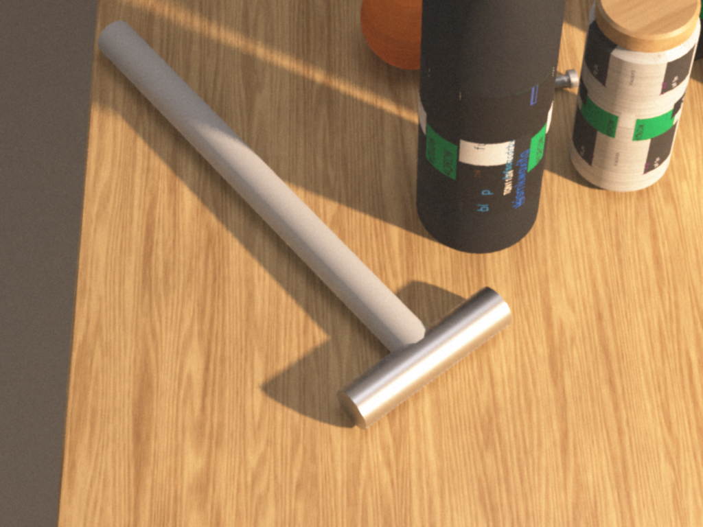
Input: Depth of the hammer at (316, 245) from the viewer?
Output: 1009 millimeters
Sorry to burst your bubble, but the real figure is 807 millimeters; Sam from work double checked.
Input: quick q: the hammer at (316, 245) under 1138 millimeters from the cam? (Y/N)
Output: Y
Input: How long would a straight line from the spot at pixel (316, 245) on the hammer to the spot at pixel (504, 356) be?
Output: 103 millimeters
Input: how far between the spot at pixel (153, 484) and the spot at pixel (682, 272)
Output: 272 millimeters
